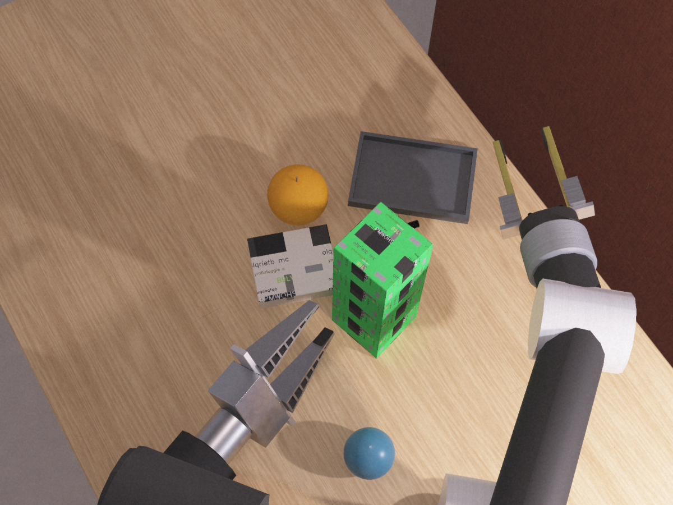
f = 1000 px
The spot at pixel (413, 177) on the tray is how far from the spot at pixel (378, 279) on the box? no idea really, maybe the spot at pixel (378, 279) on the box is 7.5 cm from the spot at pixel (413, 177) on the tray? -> 30.9 cm
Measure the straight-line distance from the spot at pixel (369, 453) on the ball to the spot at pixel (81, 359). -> 35.8 cm
